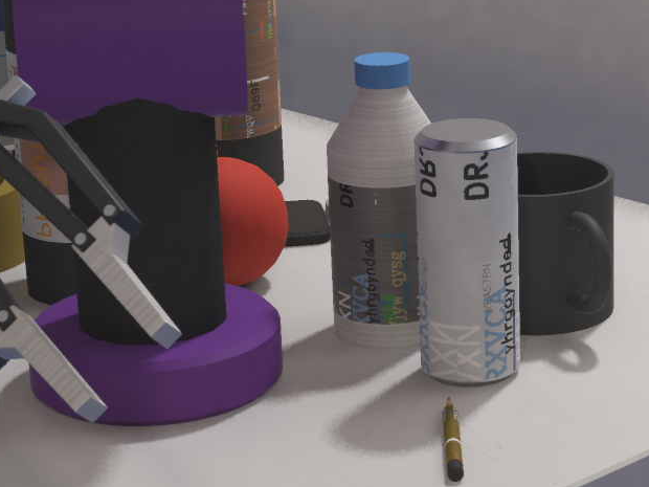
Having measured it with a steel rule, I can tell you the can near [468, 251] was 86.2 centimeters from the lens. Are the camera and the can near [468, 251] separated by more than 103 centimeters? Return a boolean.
false
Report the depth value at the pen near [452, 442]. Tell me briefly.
It's 81.7 centimeters away.
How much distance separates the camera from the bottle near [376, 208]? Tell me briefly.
90.7 centimeters from the camera.
